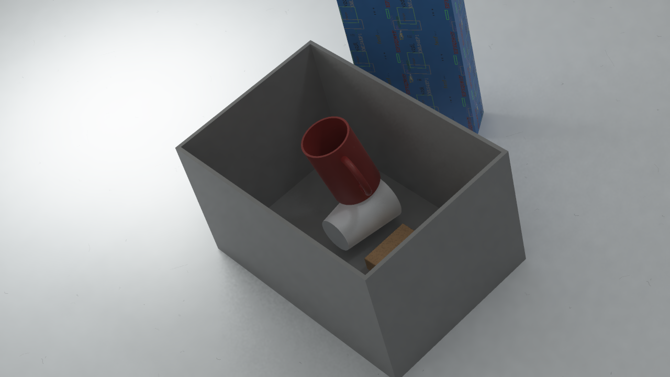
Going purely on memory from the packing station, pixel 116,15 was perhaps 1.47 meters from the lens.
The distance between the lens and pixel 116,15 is 2.42 meters.
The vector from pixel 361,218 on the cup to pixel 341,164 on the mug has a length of 0.1 meters.
